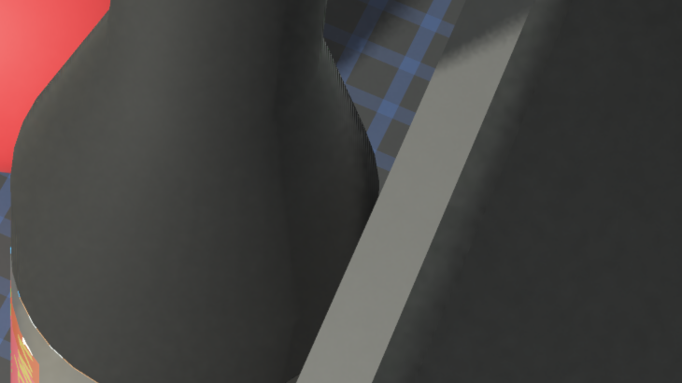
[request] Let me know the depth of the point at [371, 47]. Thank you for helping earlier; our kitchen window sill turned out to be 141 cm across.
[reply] approximately 56.9 cm
